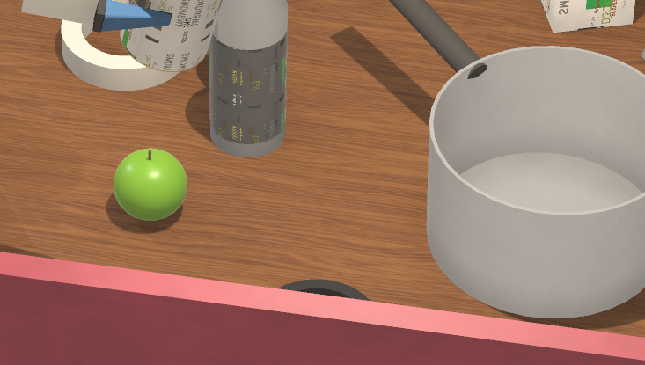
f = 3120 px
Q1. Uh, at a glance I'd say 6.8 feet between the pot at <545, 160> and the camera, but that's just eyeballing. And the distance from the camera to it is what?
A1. The camera sees the pot at <545, 160> at a depth of 8.5 feet.

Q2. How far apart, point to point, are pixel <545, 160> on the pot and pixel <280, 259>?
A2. Going straight from pixel <545, 160> on the pot to pixel <280, 259> covers 0.8 feet.

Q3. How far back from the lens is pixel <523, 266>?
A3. Pixel <523, 266> is at a depth of 8 feet.

